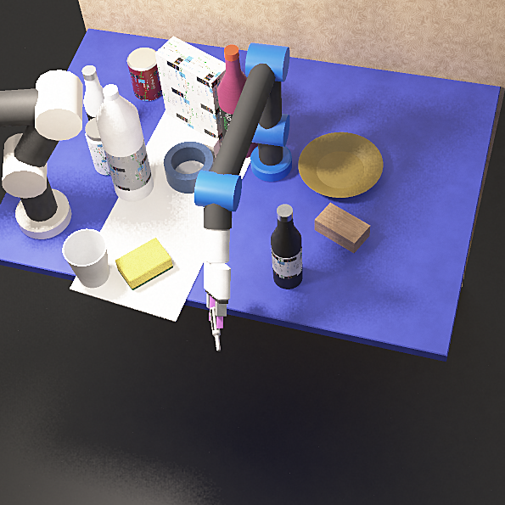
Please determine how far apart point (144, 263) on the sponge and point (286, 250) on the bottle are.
0.31 metres
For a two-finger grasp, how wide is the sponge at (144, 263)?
0.07 metres
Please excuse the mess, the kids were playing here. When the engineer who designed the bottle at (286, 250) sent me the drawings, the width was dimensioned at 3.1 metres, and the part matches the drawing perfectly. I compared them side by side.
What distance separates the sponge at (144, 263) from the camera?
2.08 metres
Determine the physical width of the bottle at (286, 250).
That 3.1 metres doesn't fit this picture. I'd estimate 0.06 metres.
